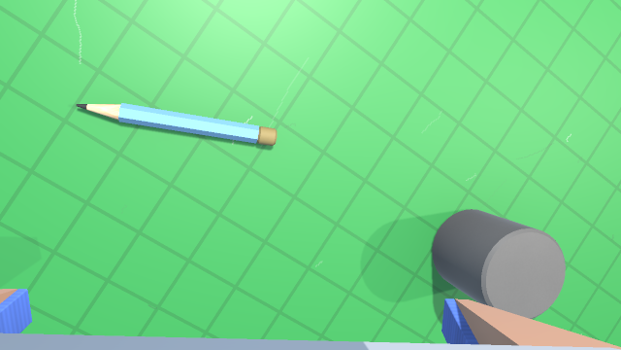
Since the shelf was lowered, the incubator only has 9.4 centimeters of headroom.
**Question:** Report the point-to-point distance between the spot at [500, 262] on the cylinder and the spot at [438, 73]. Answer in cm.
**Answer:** About 10.1 centimeters

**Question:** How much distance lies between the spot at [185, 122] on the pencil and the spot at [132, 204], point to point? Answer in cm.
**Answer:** About 4.7 centimeters

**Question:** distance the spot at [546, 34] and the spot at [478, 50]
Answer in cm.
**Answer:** About 4.2 centimeters

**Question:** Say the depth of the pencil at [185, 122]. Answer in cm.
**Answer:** About 21.8 centimeters

